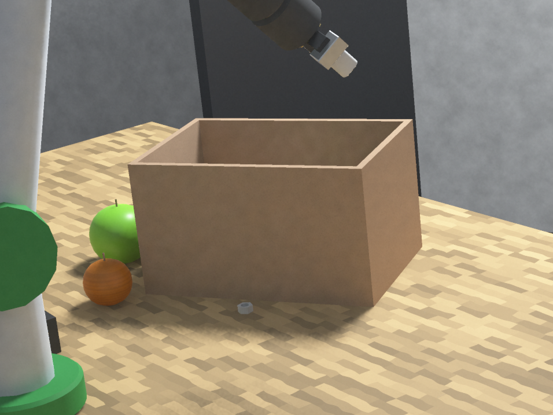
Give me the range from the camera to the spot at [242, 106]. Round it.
It's about 3m away.
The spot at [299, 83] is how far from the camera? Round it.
About 3.1m.
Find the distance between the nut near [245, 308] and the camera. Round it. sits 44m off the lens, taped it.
That 44m doesn't fit this picture. I'd estimate 1.8m.
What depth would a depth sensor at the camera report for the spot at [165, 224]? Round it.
That's 1.8m.
